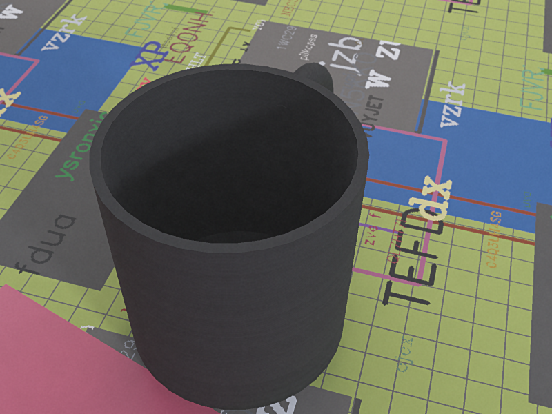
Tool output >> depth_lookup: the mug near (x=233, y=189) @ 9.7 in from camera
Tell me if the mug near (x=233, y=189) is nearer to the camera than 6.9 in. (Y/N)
N

